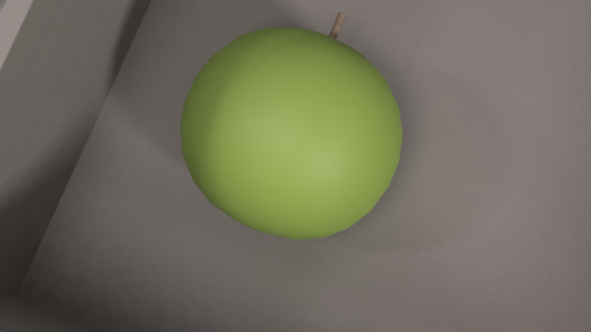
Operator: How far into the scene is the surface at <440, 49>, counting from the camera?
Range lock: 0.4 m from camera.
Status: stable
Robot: 0.4 m
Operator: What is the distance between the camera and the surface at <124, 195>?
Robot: about 0.39 m
